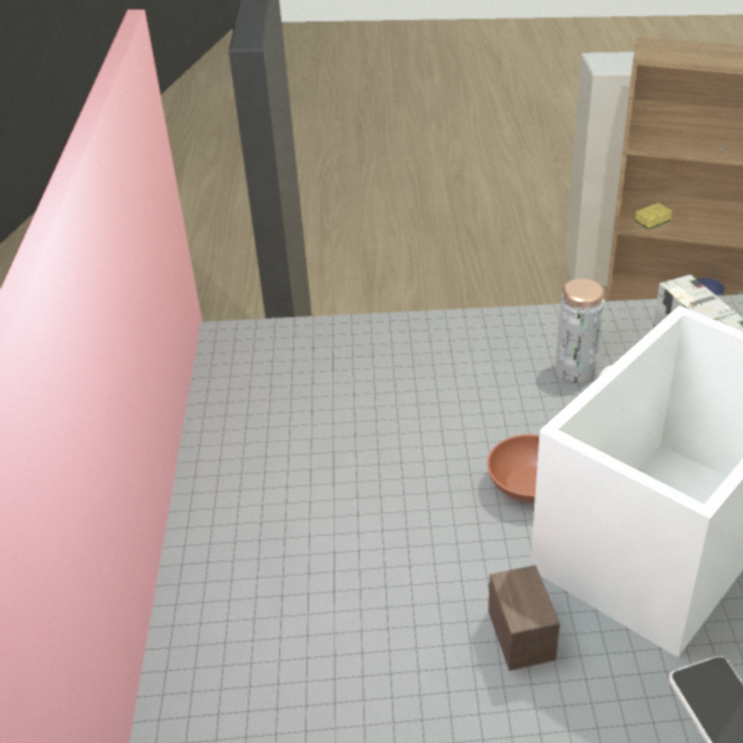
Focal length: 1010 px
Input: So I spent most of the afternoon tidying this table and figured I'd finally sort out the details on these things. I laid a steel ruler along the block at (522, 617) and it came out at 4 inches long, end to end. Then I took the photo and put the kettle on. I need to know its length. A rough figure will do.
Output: 4 inches.
